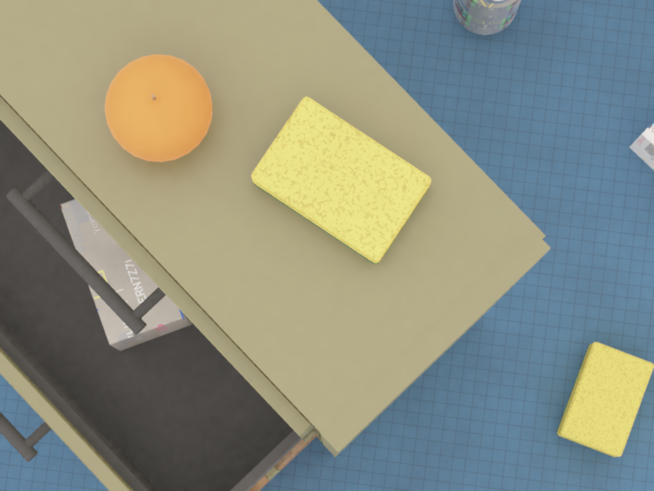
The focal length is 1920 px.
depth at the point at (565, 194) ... 1.96 metres
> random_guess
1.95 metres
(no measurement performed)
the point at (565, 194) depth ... 1.96 metres
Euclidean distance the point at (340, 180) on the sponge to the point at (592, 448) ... 0.72 metres
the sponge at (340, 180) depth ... 1.29 metres
